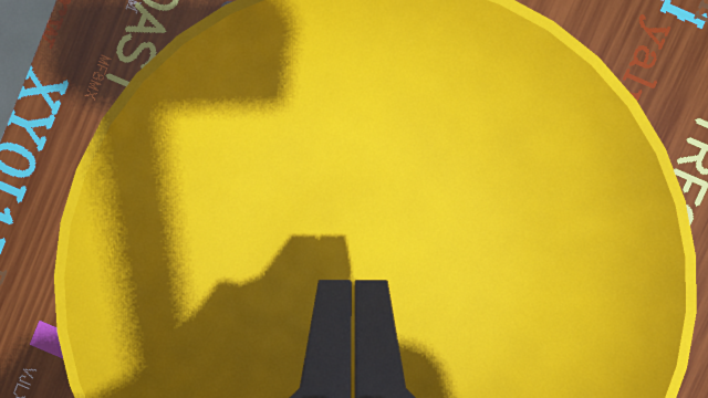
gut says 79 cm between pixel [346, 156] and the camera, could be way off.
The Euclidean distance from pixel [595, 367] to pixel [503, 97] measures 9.5 cm.
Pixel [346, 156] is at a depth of 15.7 cm.
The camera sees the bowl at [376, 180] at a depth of 15.7 cm.
